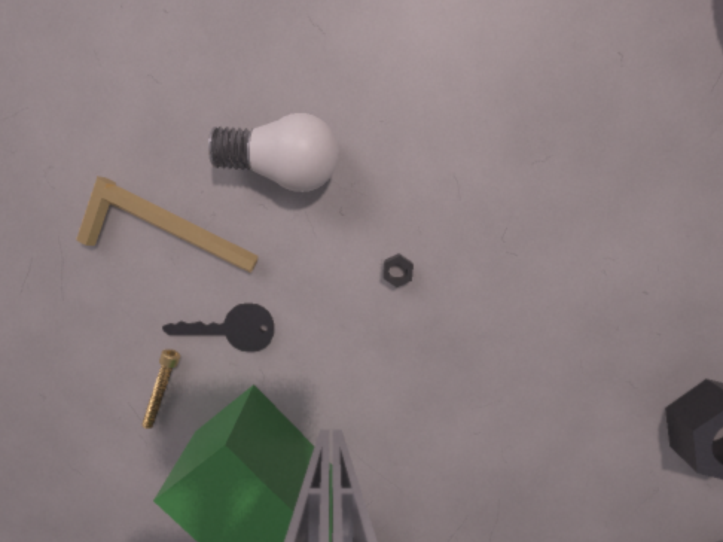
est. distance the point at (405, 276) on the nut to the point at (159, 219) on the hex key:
0.114 m
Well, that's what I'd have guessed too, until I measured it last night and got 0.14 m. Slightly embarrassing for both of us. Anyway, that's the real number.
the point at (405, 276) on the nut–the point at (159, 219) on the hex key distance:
0.14 m
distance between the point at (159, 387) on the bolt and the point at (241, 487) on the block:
0.089 m
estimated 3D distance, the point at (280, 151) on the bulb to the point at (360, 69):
0.065 m
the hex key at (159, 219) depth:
0.253 m
